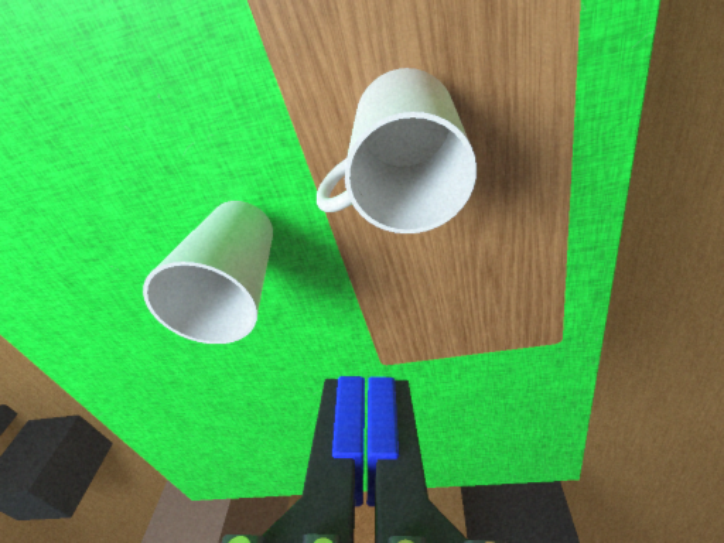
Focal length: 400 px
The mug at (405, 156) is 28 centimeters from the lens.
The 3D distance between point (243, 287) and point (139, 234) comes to 15 centimeters.
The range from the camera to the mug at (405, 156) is 28 centimeters.
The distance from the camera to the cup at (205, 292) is 30 centimeters.
